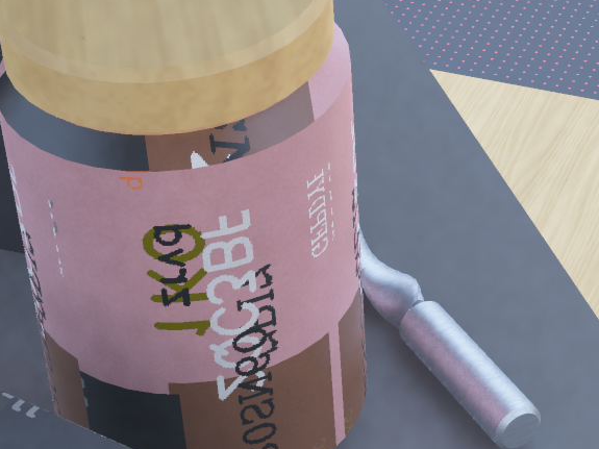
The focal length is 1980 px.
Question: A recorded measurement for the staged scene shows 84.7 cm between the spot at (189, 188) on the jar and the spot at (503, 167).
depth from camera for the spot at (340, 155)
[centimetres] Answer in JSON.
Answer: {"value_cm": 50.9}

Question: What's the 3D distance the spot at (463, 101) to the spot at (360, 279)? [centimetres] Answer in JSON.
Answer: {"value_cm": 83.6}

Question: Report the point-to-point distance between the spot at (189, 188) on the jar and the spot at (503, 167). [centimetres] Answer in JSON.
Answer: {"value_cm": 84.7}

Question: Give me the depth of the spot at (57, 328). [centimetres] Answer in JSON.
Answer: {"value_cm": 53}

